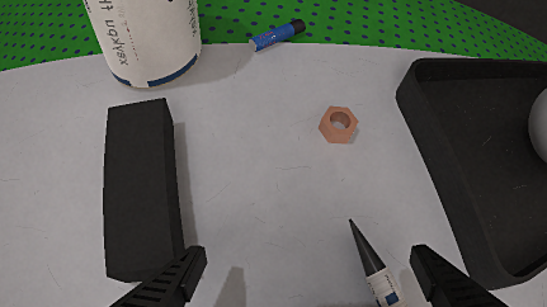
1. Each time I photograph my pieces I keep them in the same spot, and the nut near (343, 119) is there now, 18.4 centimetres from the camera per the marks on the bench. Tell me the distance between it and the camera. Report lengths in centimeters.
18.4
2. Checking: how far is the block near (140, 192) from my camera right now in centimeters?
13.2
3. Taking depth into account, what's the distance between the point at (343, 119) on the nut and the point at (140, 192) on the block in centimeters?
11.9
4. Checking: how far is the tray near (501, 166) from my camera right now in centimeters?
17.8
